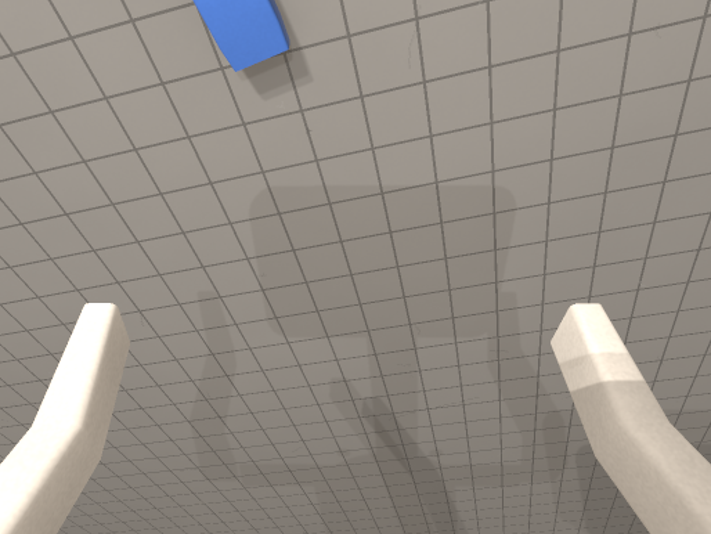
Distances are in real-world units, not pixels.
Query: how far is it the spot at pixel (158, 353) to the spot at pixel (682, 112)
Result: 0.186 meters.
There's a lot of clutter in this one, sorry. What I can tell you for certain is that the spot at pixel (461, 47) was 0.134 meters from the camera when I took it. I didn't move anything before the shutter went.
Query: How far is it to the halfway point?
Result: 0.067 meters.
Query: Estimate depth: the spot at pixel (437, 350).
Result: 0.218 meters.
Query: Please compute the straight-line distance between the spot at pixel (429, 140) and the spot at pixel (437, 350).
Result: 0.095 meters.
